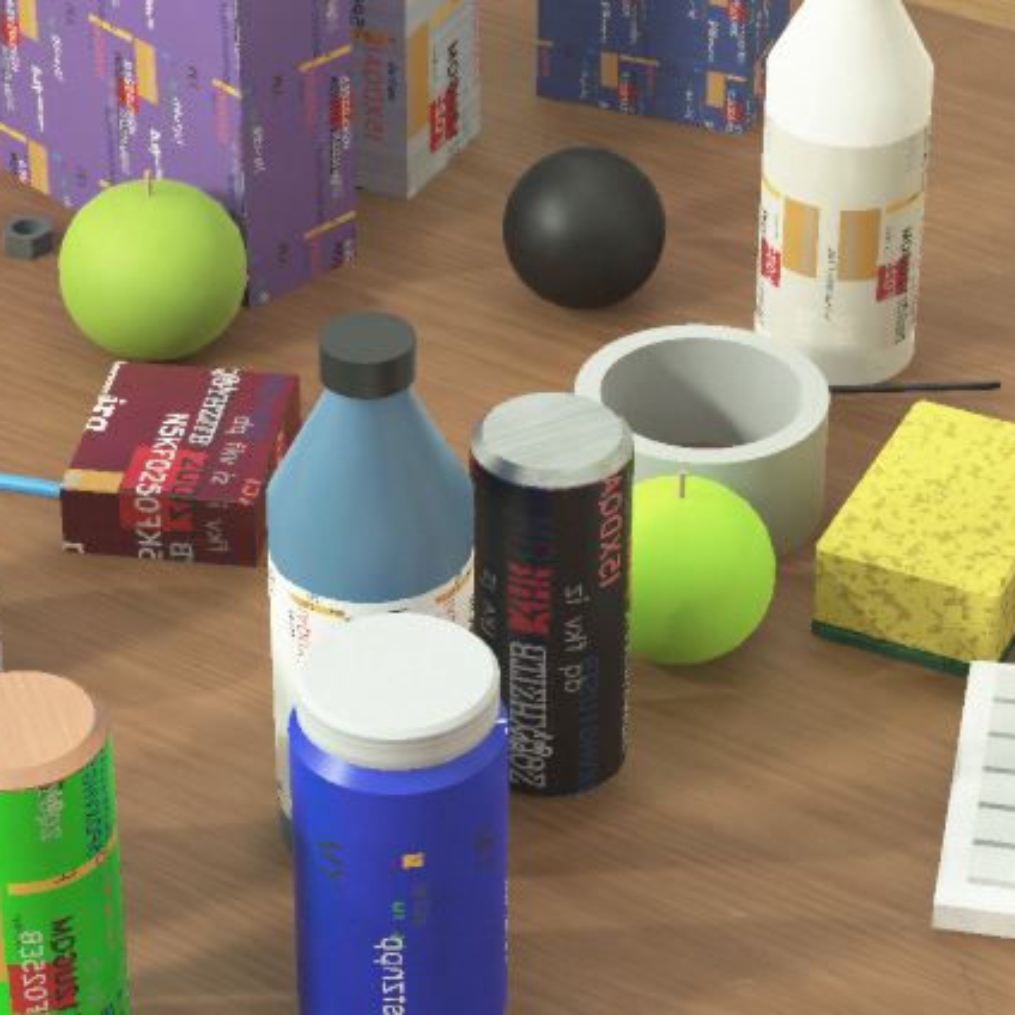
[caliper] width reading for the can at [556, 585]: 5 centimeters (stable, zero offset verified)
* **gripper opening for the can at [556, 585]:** 5 centimeters
